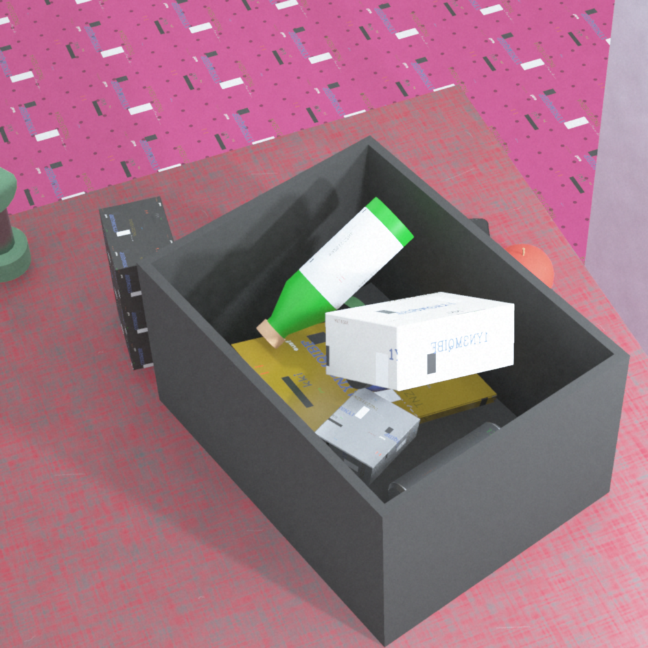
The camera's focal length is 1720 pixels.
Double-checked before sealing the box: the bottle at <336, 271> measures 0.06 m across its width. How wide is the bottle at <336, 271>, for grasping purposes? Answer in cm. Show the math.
Real span = 6.0 cm (as stated)
There's nothing to calculate: the width is 6.0 cm.
